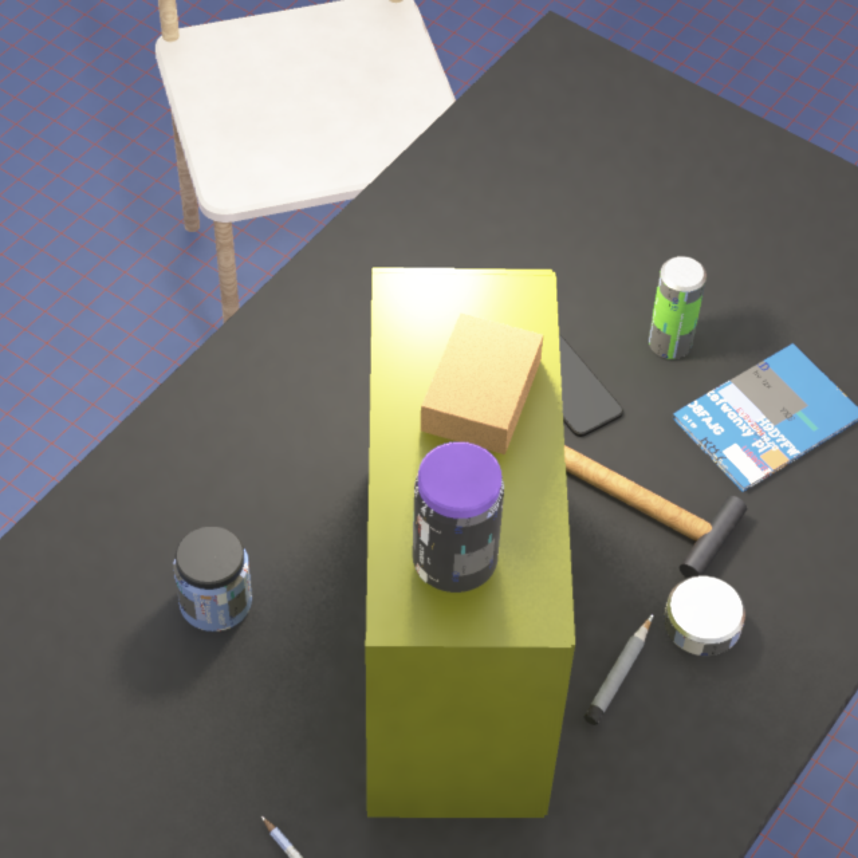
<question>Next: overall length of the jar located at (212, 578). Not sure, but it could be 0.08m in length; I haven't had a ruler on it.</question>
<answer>0.11m</answer>
